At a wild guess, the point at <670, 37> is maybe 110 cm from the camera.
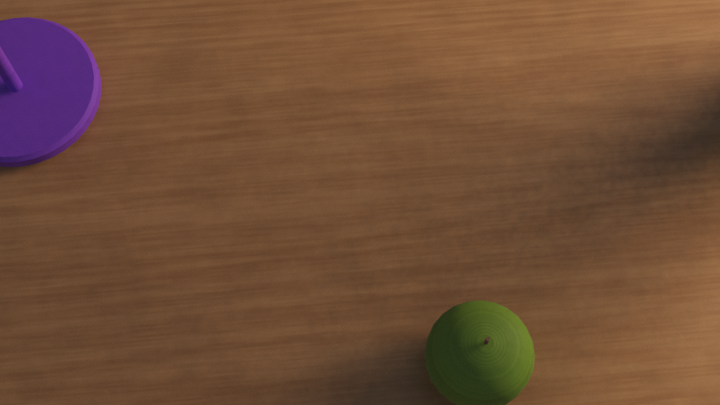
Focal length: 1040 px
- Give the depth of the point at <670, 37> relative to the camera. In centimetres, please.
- Somewhere near 79.2 cm.
